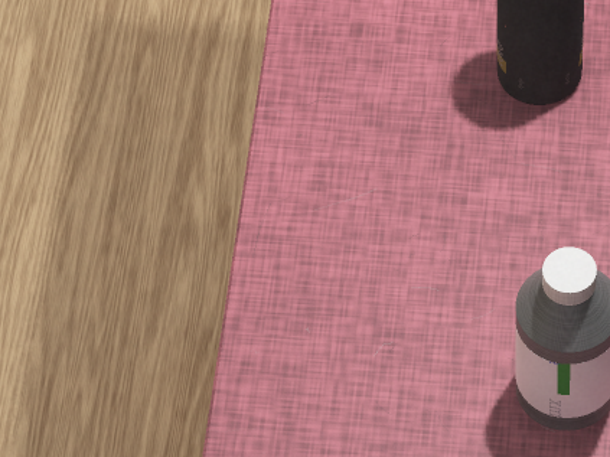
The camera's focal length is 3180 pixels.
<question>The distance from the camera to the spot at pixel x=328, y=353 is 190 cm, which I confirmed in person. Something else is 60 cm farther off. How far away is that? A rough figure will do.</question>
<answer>Going by the figure you gave, it's 250 cm.</answer>
